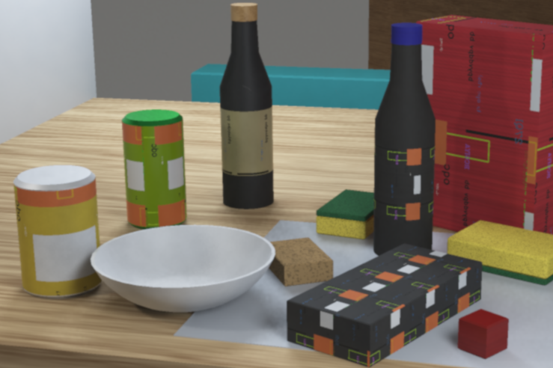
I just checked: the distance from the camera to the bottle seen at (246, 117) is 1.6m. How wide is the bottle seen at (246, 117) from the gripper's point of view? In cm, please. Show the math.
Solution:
Depth ≈ 160.0 cm (your figure)
Edge pixels: (220, 106), (272, 105)
Span in pixels = √((272 − 220)² + (106 − 105)²) = 52 px
Focal length ≈ 1110 px
Real span = depth × span in pixels / focal length = 160.0 × 52 / 1110 = 7.5 cm
